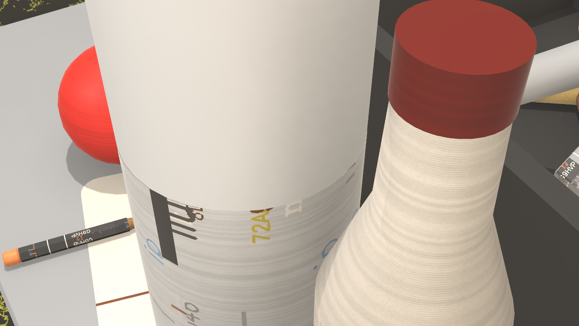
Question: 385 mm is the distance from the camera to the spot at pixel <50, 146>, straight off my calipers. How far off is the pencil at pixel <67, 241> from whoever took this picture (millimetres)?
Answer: about 328 mm

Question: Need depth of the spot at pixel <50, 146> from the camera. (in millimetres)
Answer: 385 mm

